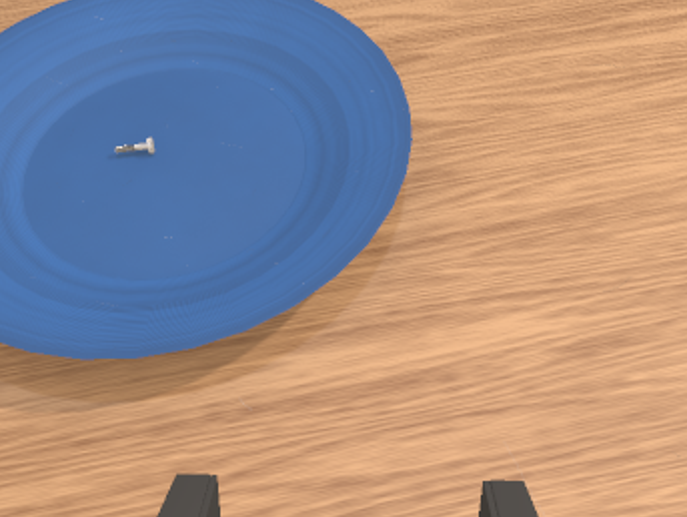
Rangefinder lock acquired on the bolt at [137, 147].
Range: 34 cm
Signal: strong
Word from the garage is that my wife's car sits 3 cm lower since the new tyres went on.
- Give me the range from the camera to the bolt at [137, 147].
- 34 cm
